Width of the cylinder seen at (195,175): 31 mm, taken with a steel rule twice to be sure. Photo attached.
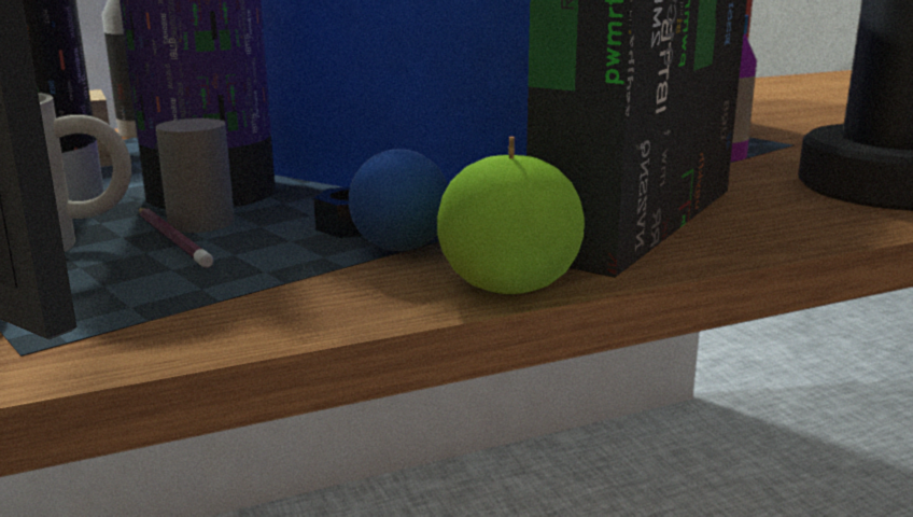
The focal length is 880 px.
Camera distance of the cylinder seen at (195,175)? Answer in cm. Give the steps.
Real span ≈ 3.1 cm, as given
Opposite edges: (163, 178), (228, 172)
Apparent span = √((228 − 163)² + (178 − 172)²) = 65 px
Depth = focal length × real span ÷ apparent span = 880 × 3.1 ÷ 65 = 42.0 cm
